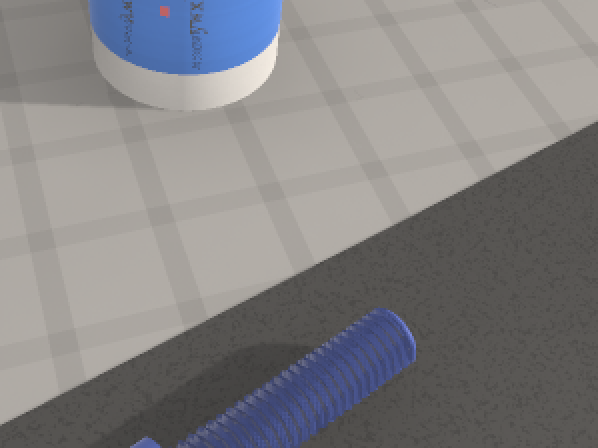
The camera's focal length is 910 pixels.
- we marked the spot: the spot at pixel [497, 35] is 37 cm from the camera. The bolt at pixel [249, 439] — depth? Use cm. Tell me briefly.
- 22 cm.
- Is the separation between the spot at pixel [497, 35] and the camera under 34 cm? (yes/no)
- no
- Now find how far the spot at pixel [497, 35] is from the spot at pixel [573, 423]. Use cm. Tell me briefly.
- Straight line: 17 cm.
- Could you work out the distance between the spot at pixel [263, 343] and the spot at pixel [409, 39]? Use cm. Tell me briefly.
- 16 cm
